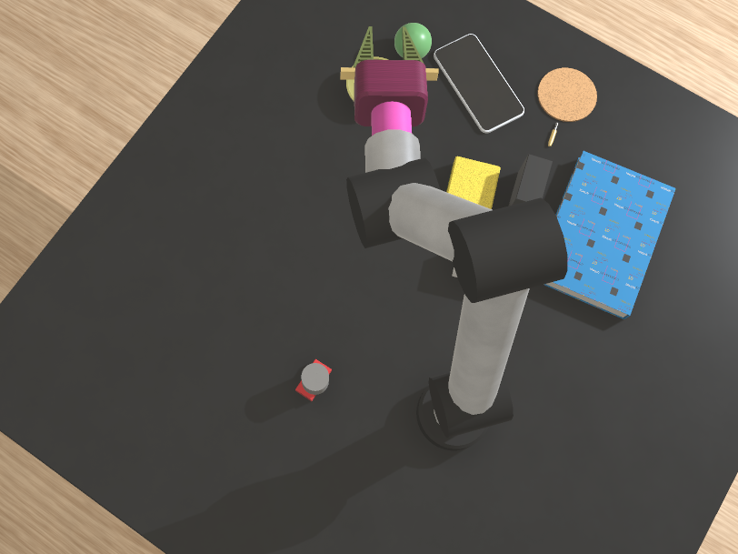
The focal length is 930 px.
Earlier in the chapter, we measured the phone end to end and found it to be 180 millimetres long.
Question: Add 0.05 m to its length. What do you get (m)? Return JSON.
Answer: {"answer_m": 0.23}

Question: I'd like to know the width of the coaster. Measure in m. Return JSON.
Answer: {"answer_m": 0.1}

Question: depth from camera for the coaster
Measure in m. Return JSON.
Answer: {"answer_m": 1.63}

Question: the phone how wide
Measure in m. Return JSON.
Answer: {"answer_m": 0.09}

